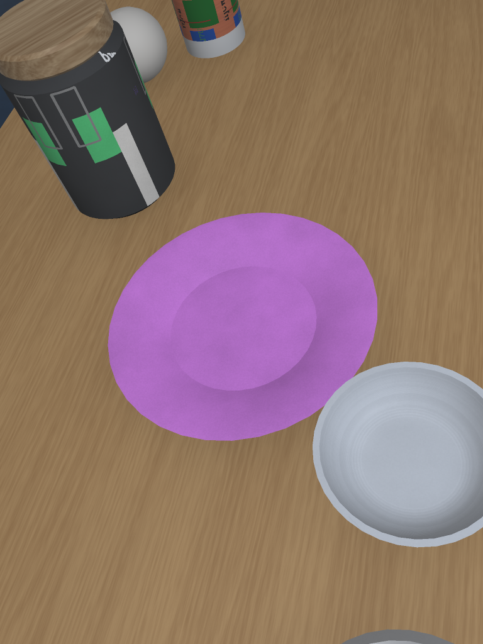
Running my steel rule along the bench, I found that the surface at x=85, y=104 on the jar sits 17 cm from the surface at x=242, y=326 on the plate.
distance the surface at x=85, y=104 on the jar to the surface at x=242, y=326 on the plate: 17 cm
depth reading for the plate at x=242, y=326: 37.7 cm
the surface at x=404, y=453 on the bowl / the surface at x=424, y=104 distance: 28.5 cm
